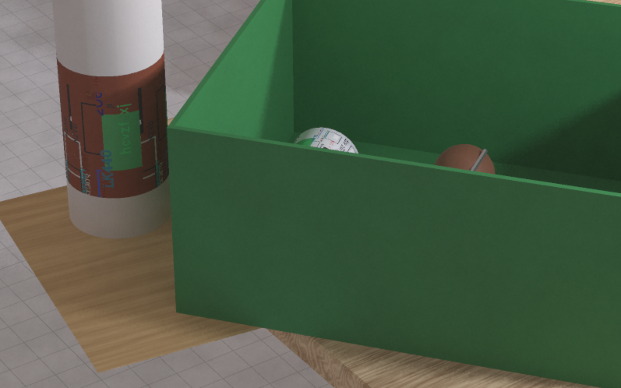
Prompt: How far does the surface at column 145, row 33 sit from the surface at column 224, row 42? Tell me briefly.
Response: Around 1.71 meters.

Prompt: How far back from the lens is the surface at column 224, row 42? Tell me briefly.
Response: The depth is 3.37 meters.

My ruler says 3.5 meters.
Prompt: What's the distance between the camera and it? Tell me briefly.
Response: 3.5 meters from the camera.

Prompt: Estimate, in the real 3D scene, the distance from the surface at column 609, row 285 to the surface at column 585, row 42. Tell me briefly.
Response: Straight line: 0.32 meters.

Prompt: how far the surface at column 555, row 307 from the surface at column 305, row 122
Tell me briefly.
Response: 0.43 meters

